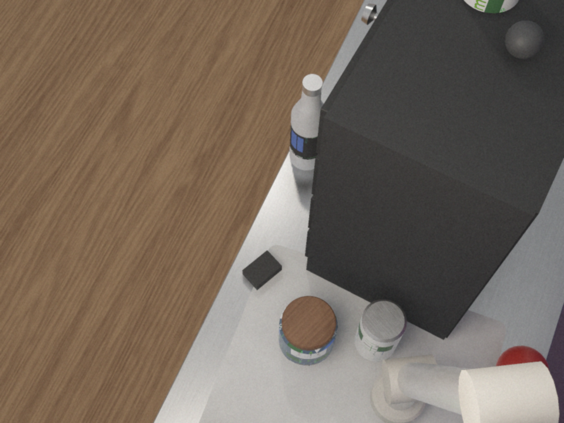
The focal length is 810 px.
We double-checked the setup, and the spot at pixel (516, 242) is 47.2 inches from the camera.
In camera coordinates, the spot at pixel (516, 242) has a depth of 47.2 inches.
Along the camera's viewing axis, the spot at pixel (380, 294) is 64.2 inches out.
